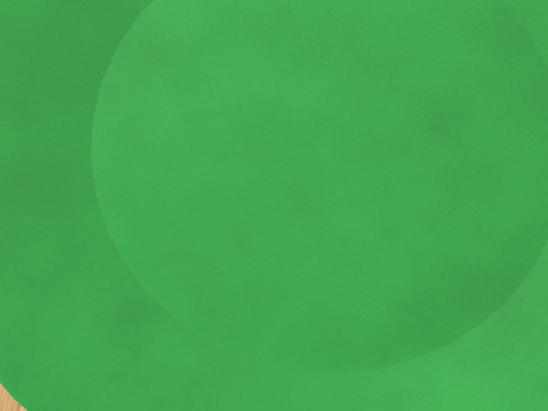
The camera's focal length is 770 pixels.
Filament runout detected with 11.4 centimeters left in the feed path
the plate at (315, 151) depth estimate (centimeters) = 22
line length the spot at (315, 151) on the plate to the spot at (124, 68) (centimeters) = 5.9
